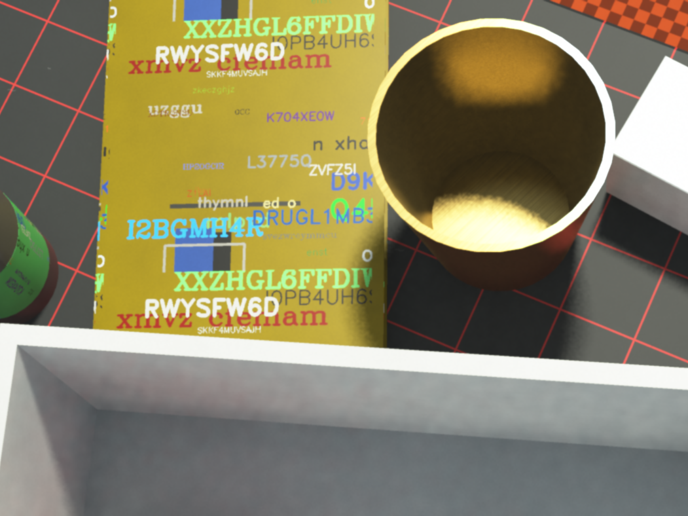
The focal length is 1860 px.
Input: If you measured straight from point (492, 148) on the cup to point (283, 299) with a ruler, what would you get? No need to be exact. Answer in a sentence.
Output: The vector from point (492, 148) on the cup to point (283, 299) has a length of 11 centimeters.
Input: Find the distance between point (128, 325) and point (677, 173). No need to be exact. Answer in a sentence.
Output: Going straight from point (128, 325) to point (677, 173) covers 23 centimeters.
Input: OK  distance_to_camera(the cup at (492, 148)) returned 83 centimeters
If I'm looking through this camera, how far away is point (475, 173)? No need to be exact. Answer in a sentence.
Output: Measured from the camera, point (475, 173) is 83 centimeters away.
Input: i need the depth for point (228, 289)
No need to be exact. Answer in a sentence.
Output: Point (228, 289) is at a depth of 82 centimeters.
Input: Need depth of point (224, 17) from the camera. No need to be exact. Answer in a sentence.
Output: Point (224, 17) has a depth from the camera of 85 centimeters.
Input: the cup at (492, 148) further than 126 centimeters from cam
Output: no
